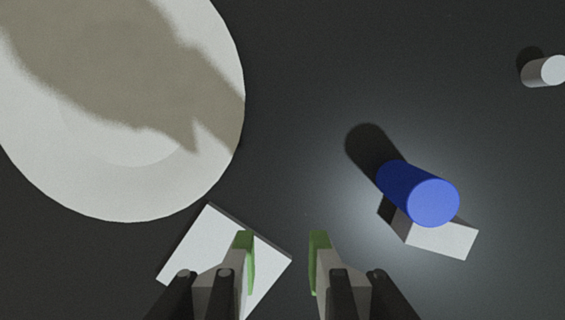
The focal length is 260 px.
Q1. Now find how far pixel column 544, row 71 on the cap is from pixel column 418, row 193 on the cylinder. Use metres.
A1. 0.142 metres.

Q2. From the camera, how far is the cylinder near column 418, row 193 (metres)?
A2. 0.169 metres.

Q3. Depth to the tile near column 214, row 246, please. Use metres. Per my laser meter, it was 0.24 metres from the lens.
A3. 0.24 metres.

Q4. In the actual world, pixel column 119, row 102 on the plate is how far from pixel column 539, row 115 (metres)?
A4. 0.355 metres.

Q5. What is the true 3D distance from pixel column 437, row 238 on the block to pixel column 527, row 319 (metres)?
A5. 0.155 metres.

